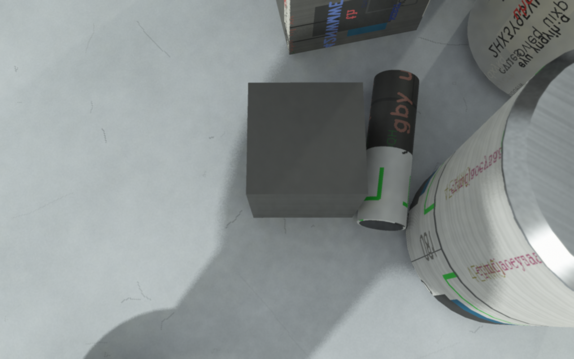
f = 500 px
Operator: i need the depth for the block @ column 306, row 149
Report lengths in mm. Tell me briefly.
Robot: The block @ column 306, row 149 sits 187 mm from the camera.
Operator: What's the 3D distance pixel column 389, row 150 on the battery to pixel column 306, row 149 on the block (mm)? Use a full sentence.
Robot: Between pixel column 389, row 150 on the battery and pixel column 306, row 149 on the block, the distance is 45 mm.
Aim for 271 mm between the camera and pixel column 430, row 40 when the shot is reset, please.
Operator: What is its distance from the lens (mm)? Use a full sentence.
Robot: Relative to the camera, pixel column 430, row 40 sits at a depth of 250 mm.
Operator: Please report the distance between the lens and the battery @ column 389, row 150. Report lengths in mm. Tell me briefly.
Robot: The battery @ column 389, row 150 sits 212 mm from the camera.
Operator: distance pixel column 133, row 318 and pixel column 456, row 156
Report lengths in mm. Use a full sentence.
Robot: The direct distance between pixel column 133, row 318 and pixel column 456, row 156 works out to 148 mm.
